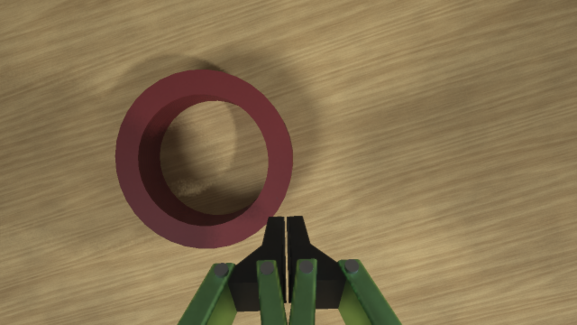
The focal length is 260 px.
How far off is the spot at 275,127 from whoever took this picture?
I'd say 147mm.
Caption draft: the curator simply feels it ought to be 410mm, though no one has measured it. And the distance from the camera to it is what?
Around 147mm.
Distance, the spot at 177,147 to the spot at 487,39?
Around 208mm.
